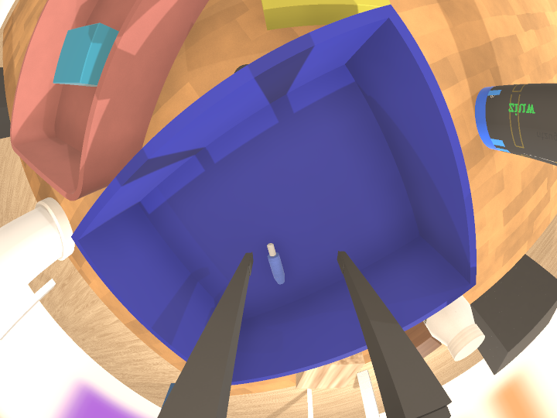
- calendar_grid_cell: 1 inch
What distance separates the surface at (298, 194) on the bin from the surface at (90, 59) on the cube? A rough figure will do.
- 8 inches
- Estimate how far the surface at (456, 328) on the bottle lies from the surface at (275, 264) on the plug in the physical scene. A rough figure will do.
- 6 inches
